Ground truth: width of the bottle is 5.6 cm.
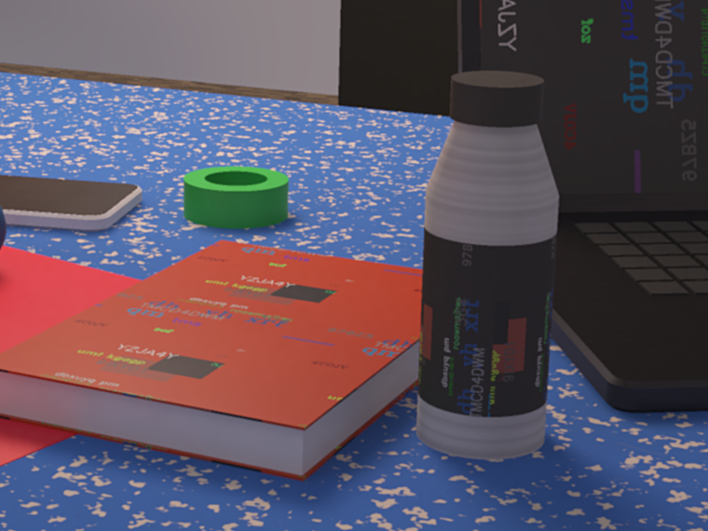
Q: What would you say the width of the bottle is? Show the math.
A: True span ≈ 5.6 cm (your figure)
So the width is 5.6 cm.
